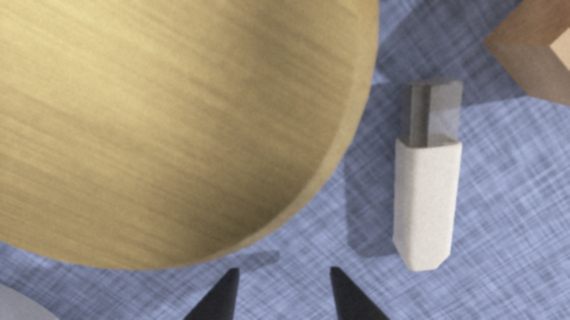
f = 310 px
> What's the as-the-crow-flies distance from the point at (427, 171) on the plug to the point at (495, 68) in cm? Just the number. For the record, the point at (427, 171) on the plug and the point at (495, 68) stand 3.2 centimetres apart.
3.2
